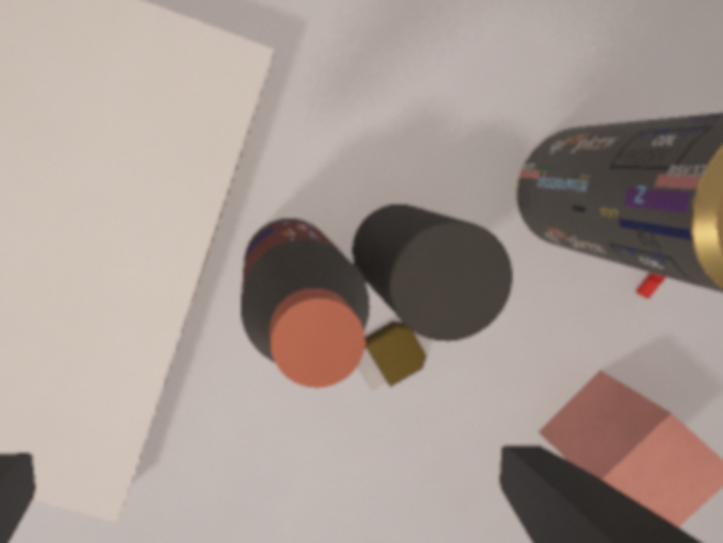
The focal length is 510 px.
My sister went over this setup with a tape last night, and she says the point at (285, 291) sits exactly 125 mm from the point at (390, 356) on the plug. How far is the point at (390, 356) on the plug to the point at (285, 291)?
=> 125 mm
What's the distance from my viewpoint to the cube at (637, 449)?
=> 274 mm
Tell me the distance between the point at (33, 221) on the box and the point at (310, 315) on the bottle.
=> 146 mm
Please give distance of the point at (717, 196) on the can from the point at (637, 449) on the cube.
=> 147 mm
